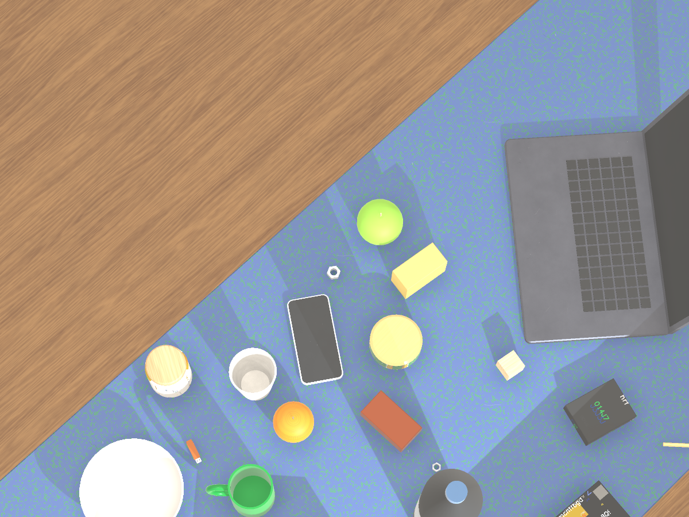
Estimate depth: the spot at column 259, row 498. About 8.2 ft.
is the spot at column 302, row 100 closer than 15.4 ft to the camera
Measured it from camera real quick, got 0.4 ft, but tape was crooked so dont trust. Yes.
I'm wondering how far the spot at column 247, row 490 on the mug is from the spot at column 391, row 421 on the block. About 0.8 ft.
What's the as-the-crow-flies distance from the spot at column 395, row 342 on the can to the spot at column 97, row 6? About 4.6 ft.
